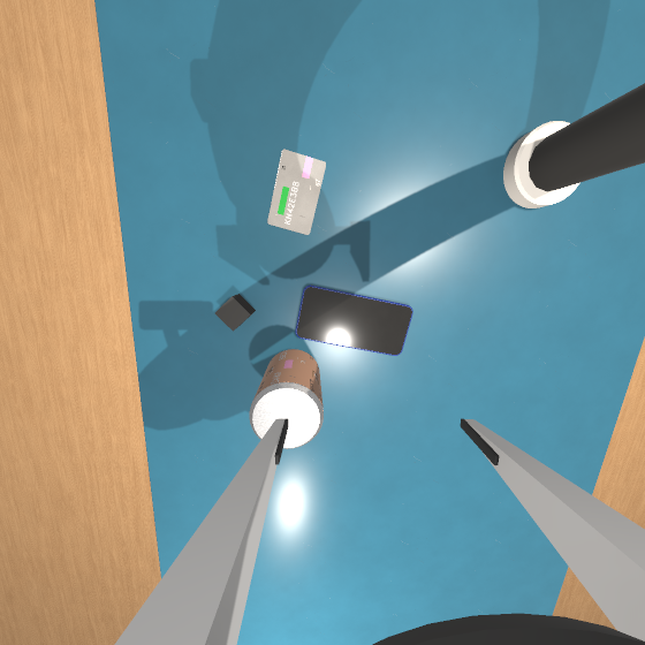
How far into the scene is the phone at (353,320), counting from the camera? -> 33.1 centimetres
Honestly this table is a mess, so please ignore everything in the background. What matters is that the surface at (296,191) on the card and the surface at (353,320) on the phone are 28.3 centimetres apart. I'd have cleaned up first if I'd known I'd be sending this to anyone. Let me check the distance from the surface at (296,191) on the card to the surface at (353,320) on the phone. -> 28.3 centimetres
